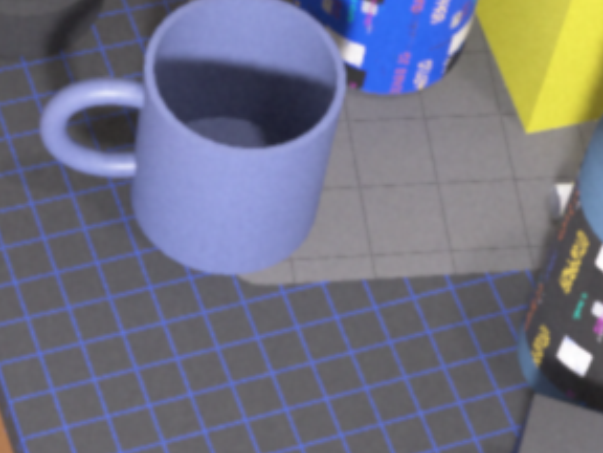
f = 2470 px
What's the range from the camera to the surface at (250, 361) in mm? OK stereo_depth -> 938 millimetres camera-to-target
938
